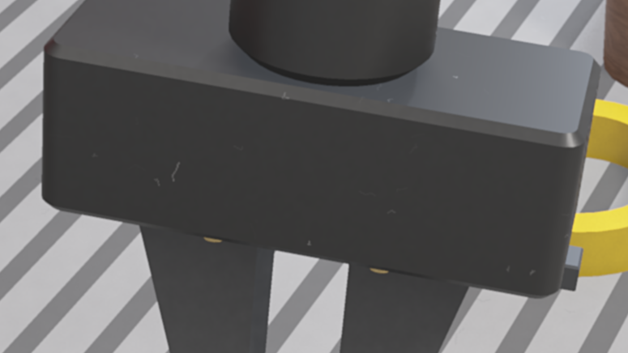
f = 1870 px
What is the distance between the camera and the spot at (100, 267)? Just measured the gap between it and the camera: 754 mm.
754 mm
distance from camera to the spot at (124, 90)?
~335 mm
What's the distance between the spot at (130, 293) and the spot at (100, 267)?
~22 mm
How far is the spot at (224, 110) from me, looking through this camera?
~333 mm
